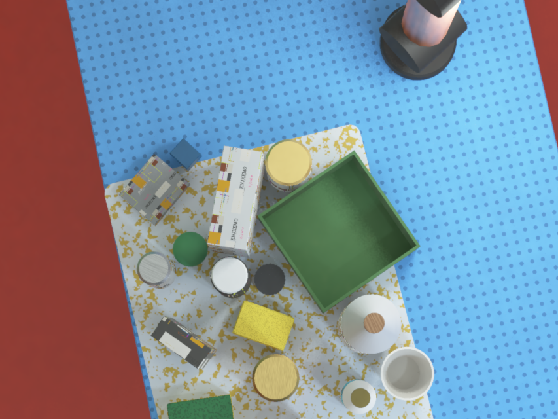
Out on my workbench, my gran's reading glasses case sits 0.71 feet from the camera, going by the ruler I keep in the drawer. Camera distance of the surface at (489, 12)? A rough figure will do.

9 feet.

